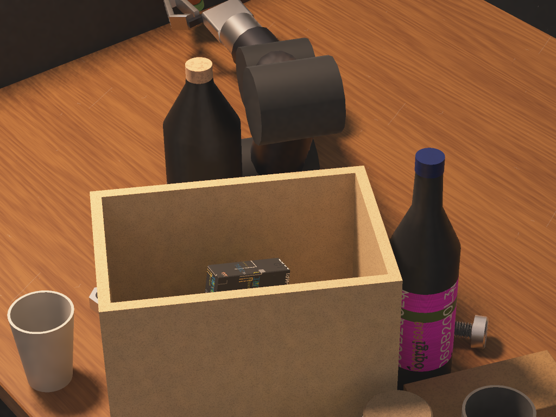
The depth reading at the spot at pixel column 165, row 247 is 5.4 feet.
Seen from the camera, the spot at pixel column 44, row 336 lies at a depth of 5.2 feet.
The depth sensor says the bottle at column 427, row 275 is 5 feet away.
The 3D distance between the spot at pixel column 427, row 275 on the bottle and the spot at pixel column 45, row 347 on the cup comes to 1.4 feet.
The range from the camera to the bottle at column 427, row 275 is 5 feet.
